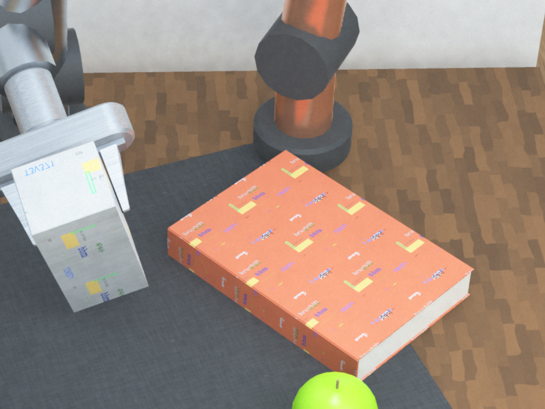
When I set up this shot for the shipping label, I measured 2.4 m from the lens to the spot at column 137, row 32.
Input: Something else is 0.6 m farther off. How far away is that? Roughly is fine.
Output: 3 m
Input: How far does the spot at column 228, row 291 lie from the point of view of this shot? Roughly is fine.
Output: 2 m
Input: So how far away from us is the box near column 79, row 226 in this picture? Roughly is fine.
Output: 1.8 m
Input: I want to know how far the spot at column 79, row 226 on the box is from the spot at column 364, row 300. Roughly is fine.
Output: 0.4 m
